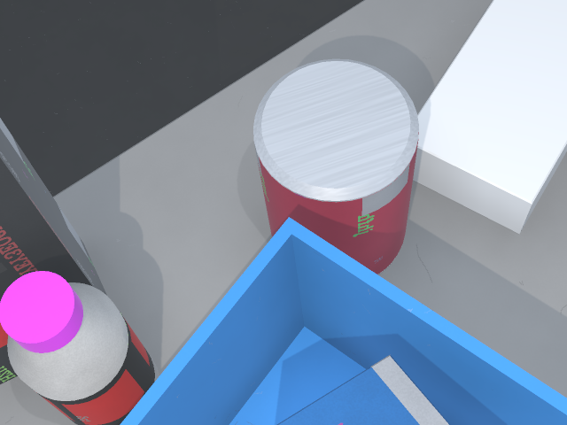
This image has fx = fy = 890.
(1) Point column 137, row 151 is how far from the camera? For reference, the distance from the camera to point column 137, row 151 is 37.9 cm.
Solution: 37.9 cm.
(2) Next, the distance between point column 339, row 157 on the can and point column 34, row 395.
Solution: 15.2 cm.
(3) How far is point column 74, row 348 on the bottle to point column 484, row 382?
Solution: 12 cm.
